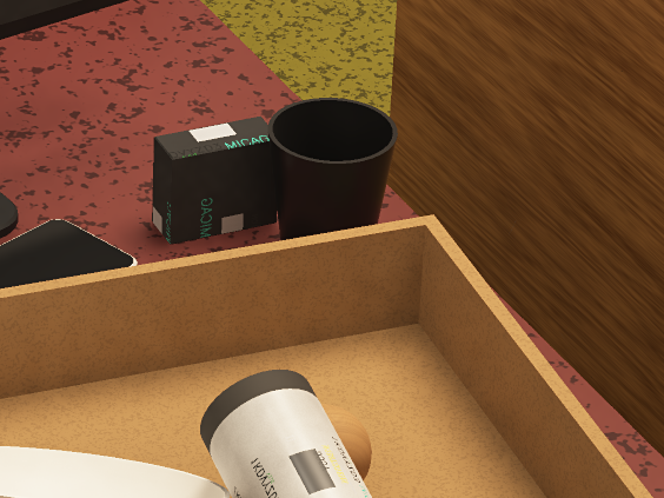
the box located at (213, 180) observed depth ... 2.4 metres.
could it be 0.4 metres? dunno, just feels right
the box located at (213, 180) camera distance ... 2.4 metres.
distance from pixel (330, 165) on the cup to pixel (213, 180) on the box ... 0.1 metres.
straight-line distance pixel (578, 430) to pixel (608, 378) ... 0.6 metres.
